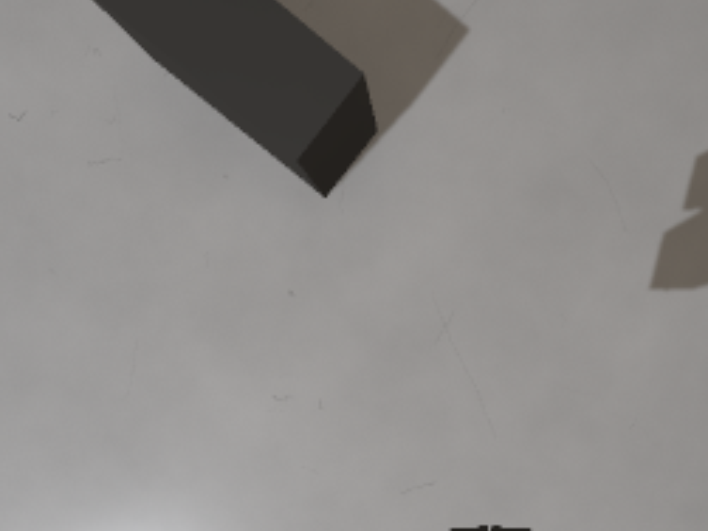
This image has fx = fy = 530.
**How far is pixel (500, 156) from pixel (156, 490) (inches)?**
Approx. 8 inches.

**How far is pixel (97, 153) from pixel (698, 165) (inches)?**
Approx. 10 inches.

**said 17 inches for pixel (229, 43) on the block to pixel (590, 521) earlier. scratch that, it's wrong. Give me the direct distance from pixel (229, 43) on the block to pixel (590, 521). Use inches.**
Approx. 9 inches.

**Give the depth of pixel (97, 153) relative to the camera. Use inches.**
Approx. 10 inches.

